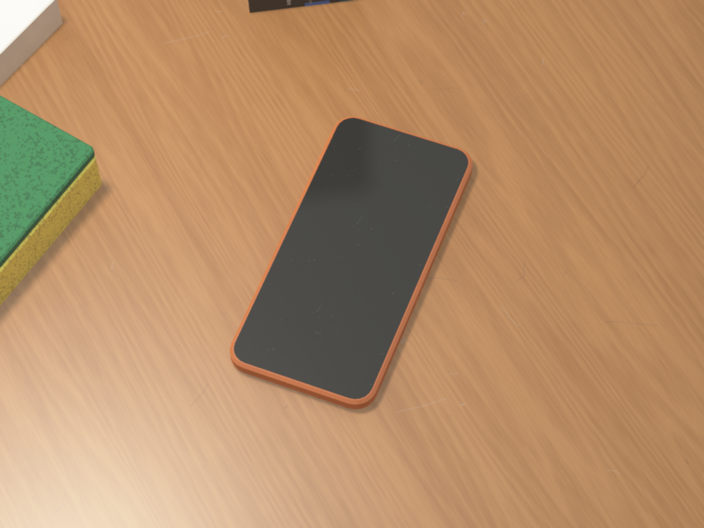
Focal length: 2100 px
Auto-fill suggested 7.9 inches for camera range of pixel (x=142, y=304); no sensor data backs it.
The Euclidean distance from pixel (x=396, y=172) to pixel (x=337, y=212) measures 1.5 inches.
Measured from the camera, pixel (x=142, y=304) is 40.1 inches away.
